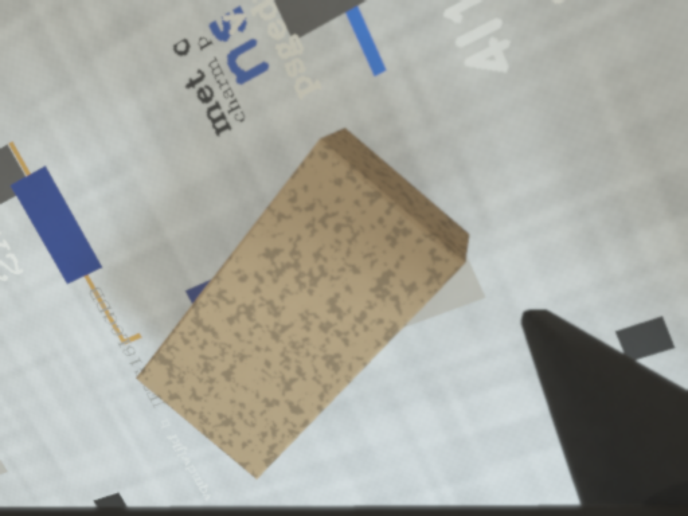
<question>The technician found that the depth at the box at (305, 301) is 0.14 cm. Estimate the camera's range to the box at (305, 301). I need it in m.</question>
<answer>I think there's been a mix-up: it looks like 0.14m, not 0.14 cm.</answer>
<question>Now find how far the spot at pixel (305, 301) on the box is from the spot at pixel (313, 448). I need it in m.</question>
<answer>0.06m.</answer>
